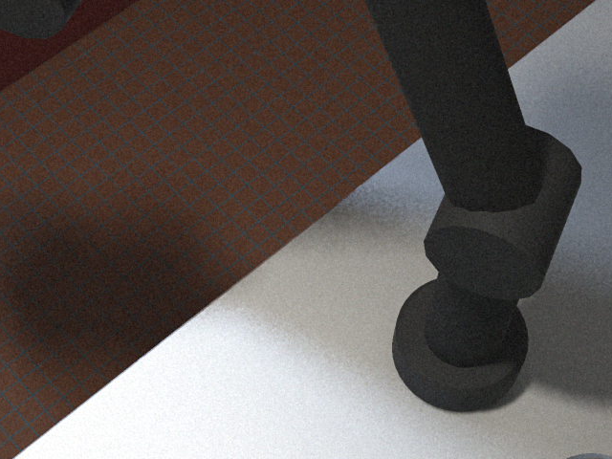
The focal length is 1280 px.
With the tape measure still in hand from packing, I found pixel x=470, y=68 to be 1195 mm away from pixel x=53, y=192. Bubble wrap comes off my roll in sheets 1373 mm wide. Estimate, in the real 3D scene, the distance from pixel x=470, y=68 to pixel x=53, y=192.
1195 mm
